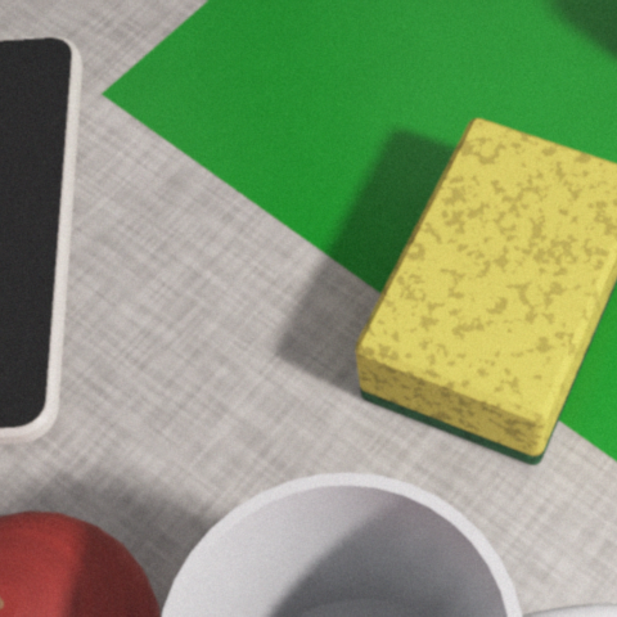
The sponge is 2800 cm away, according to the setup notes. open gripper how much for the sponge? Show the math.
2800 cm can't be right, so I'll go by the picture.
Distance ≈ 41.2 cm
Edges: (407, 245), (596, 326)
Apparent size = √((596 − 407)² + (326 − 245)²) = 206 px
Focal length ≈ 1430 px
Real size = distance × apparent size / focal length = 41.2 × 206 / 1430 = 5.9 cm
